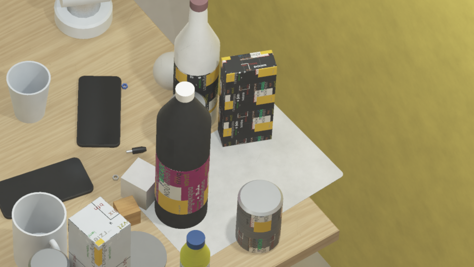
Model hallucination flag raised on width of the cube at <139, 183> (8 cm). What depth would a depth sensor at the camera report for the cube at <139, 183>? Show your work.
Physical size ≈ 5.8 cm
Opposite edges: (124, 173), (154, 190)
Size in pixels = √((154 − 124)² + (190 − 173)²) = 34 px
Focal length ≈ 2730 px
Distance from the camera = focal length × physical size ÷ size in pixels = 2730 × 5.8 ÷ 34 = 465.7 cm
